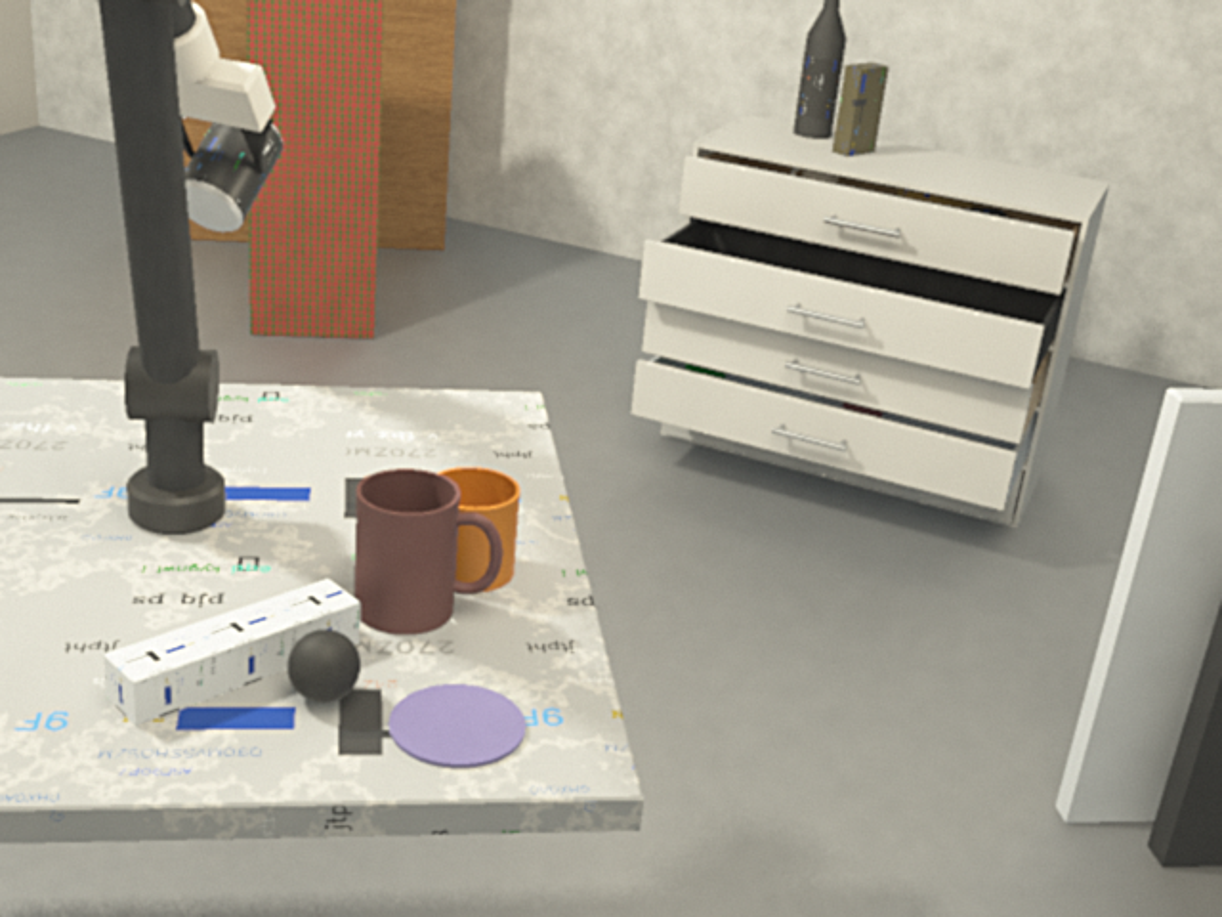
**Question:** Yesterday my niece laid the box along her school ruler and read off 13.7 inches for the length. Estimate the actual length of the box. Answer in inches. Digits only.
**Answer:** 13.7

